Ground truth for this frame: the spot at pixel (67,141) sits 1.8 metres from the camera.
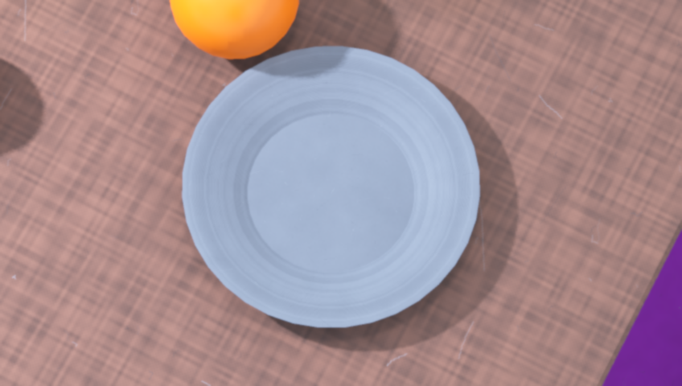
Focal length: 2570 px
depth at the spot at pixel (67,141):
1.8 metres
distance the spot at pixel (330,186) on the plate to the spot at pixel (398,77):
0.1 metres
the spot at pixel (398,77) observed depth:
1.8 metres
